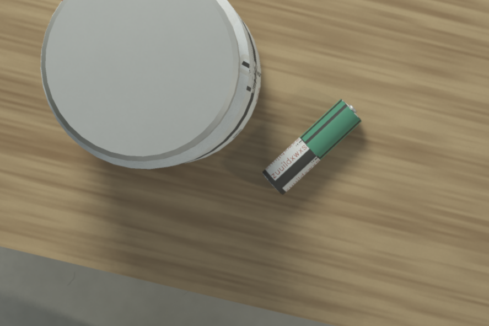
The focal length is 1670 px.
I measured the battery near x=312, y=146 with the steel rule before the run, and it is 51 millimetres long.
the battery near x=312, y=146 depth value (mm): 760
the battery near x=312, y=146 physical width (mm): 14
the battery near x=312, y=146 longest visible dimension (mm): 51
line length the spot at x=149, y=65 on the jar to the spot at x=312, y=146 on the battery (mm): 141
